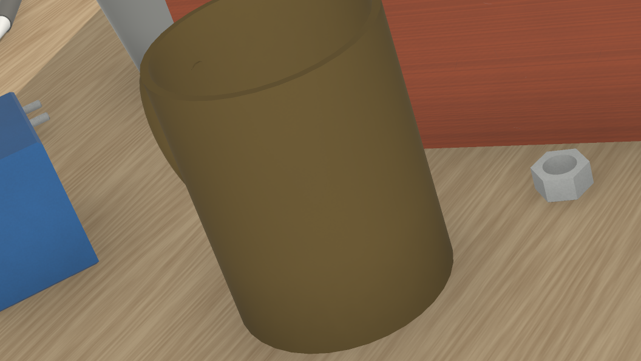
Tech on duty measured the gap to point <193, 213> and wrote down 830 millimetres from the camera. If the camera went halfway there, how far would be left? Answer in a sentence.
That comes to 415 millimetres.

